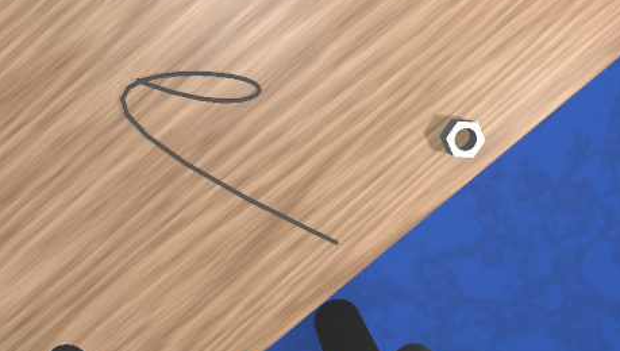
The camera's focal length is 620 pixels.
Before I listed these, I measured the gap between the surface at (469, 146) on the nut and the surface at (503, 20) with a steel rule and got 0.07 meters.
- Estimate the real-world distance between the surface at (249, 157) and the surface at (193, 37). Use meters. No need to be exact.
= 0.07
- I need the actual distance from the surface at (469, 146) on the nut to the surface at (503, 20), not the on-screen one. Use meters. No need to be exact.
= 0.07
